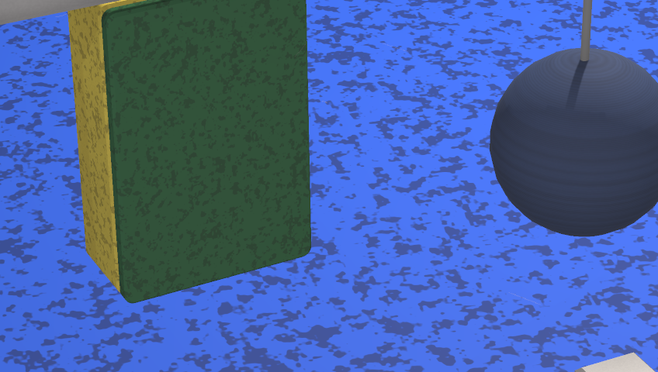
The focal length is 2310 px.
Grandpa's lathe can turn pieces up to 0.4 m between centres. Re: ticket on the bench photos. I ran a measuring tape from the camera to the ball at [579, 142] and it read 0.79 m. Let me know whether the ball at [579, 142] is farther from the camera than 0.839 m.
no
